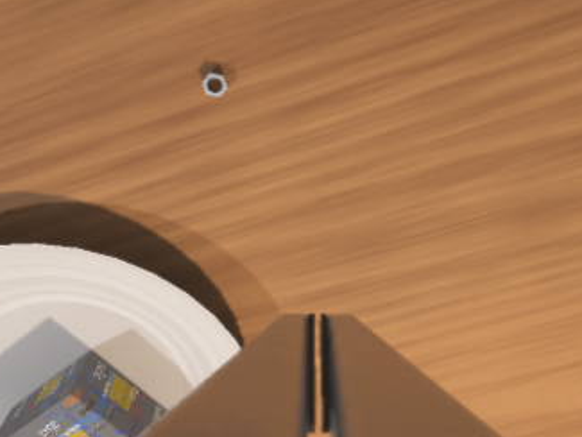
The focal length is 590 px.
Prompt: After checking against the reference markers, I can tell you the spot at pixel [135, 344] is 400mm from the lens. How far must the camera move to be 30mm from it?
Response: 370mm

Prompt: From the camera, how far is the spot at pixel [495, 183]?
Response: ~342mm

